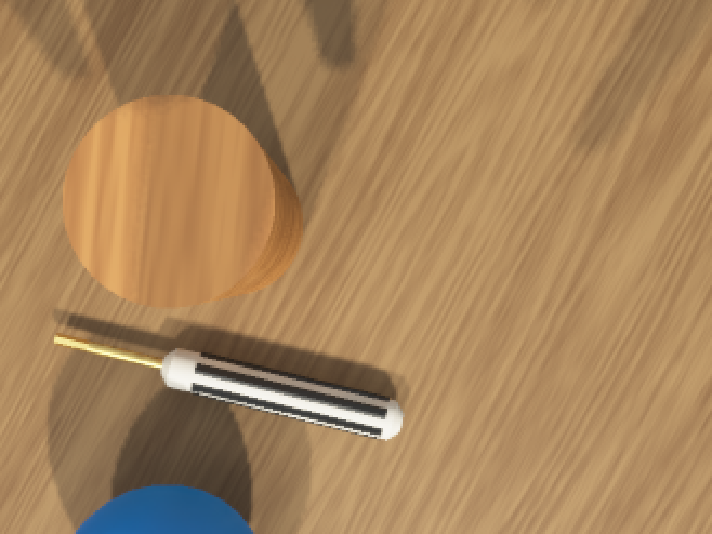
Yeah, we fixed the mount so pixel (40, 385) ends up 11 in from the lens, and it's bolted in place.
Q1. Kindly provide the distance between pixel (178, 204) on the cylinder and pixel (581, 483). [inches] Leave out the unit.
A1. 7

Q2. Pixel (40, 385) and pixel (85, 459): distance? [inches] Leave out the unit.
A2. 1

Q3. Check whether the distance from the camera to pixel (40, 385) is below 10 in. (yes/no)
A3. No

